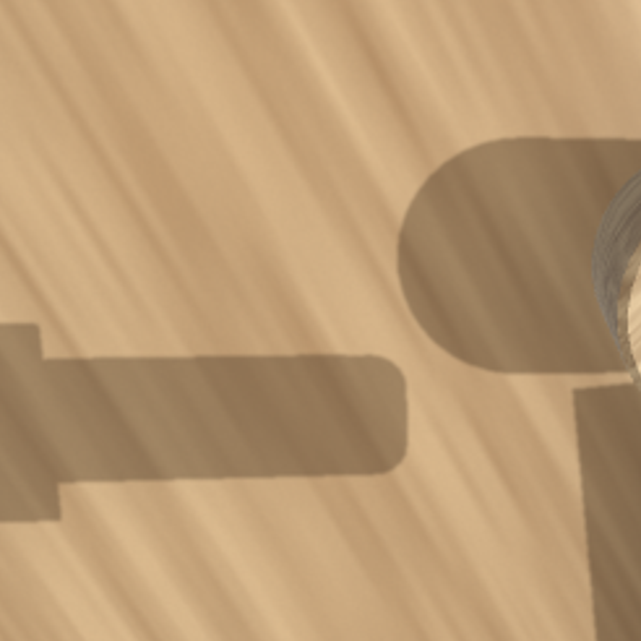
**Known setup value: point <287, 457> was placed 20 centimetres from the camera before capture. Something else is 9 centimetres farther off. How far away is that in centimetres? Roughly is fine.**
29 centimetres

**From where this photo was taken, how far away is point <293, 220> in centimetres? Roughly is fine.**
19 centimetres

